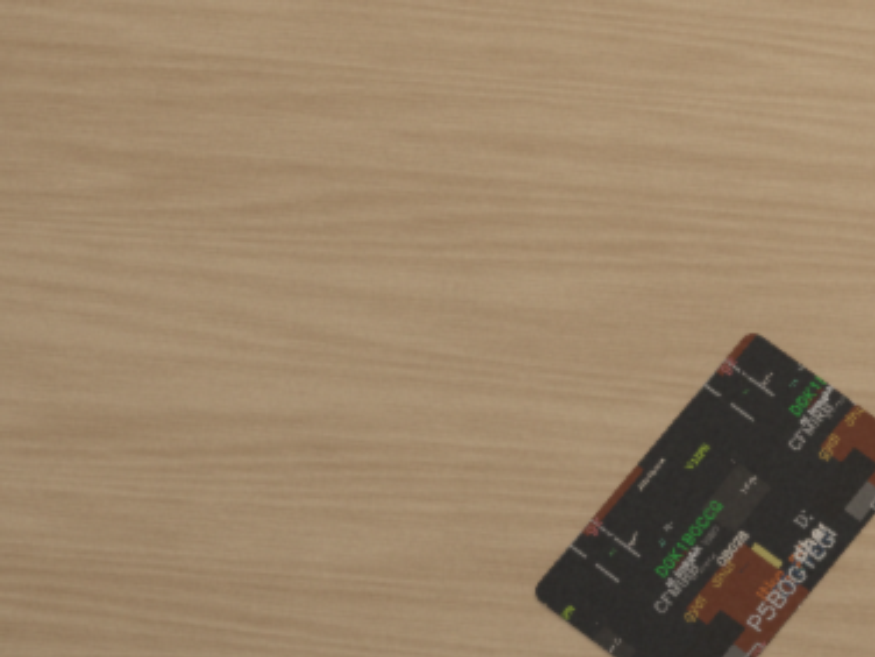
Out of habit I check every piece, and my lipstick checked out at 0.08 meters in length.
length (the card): 0.09 meters
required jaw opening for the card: 0.05 meters
